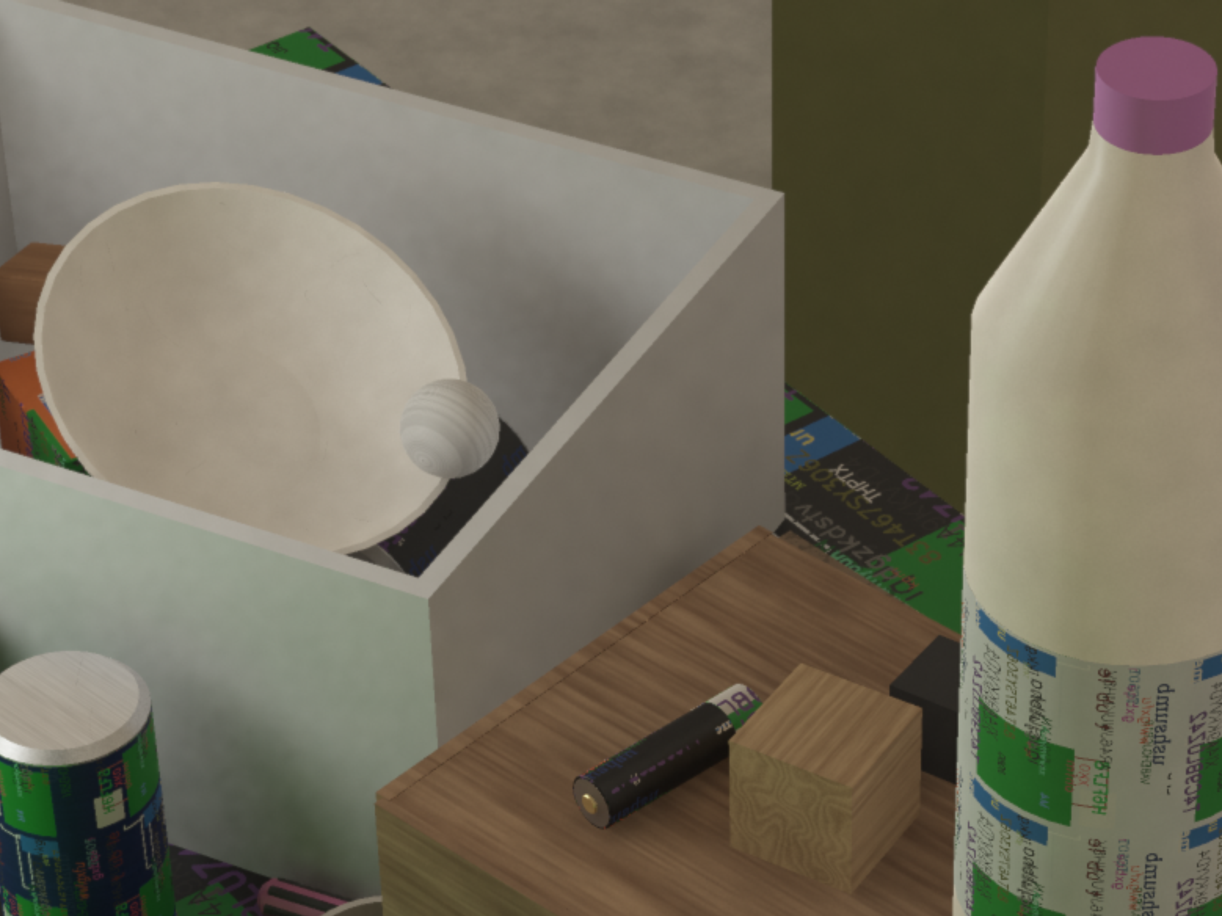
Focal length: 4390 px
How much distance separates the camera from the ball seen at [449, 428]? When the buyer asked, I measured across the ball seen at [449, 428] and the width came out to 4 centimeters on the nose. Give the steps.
Actual size: about 4.0 cm (from the question)
Opposite edges: (400, 428), (498, 428)
Apparent size = 498 - 400 = 98 px
Distance = focal length * actual size / apparent size = 4390 * 4.0 / 98 = 179.2 cm
